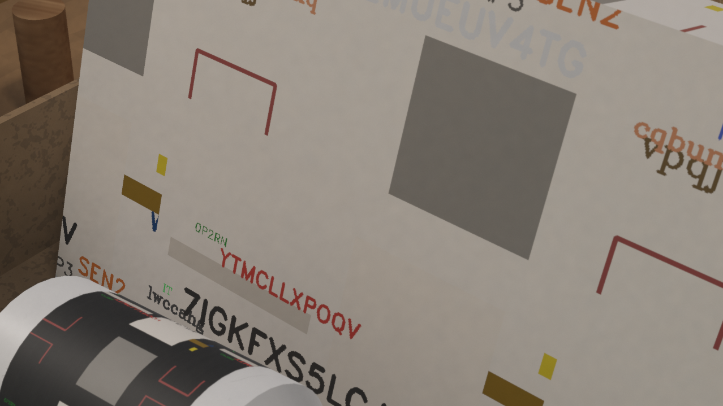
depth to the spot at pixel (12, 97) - 0.653 m
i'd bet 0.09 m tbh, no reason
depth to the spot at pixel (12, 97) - 0.653 m
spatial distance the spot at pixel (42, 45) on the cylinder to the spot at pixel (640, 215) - 0.363 m
